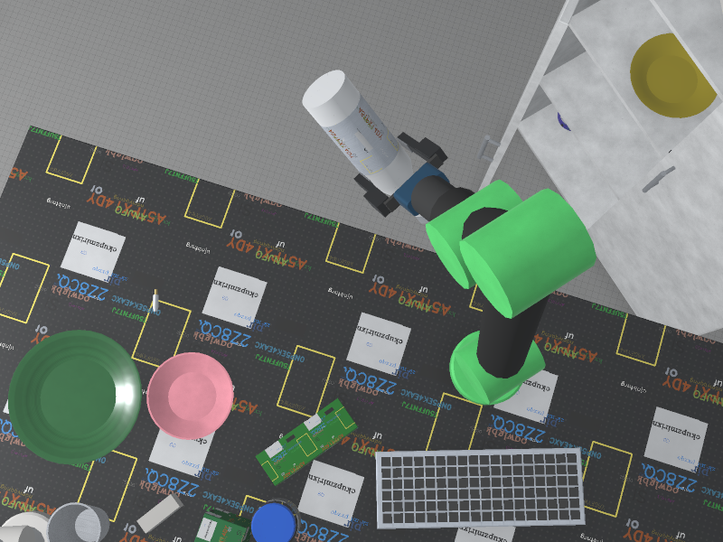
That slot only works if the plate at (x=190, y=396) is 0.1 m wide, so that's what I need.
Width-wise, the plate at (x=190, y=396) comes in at 0.15 m.
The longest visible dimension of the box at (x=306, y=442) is 0.16 m.
